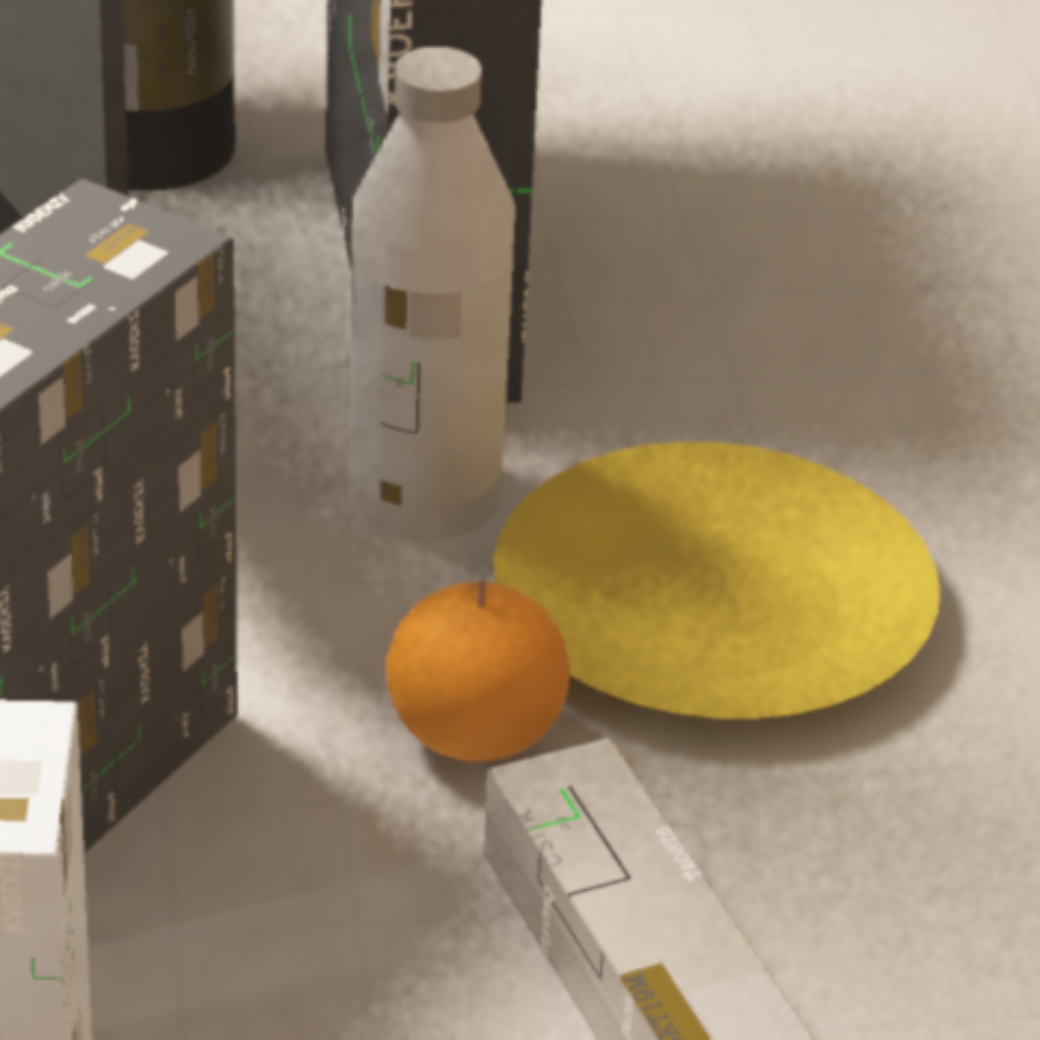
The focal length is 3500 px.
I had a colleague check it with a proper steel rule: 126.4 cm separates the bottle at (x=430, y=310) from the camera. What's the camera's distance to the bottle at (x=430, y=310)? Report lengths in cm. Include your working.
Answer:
Depth = 126.4 cm (given)
Answer: 126.4 cm
